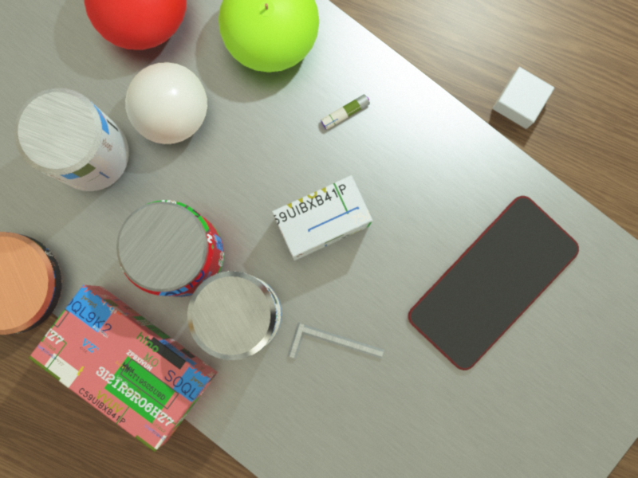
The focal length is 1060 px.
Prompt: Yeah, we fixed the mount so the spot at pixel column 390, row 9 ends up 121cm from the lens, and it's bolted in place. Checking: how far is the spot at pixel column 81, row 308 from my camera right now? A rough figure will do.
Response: 109cm

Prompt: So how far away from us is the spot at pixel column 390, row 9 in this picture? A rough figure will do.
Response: 121cm

